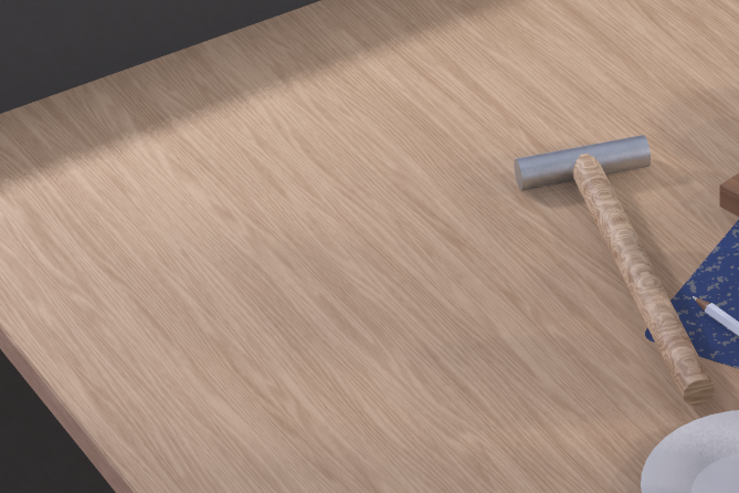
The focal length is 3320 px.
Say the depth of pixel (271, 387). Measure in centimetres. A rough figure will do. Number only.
255
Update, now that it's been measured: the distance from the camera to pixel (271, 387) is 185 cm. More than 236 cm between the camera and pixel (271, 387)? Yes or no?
No
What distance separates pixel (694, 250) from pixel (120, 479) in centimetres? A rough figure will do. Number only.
37
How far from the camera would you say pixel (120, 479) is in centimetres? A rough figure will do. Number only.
180
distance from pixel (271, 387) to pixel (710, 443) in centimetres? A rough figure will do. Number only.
25
